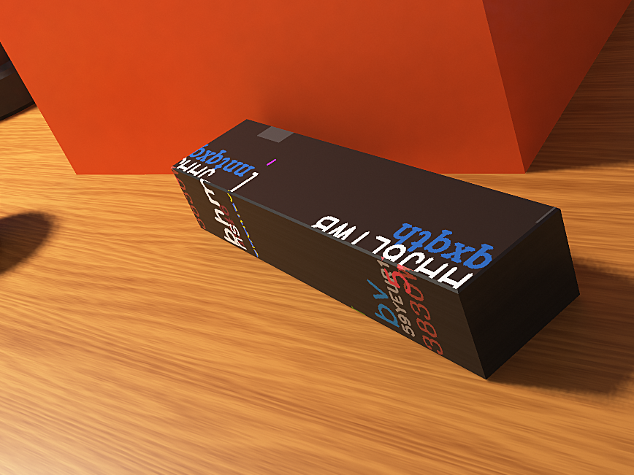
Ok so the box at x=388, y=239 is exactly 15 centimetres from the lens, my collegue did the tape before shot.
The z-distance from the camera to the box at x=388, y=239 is 15 centimetres.
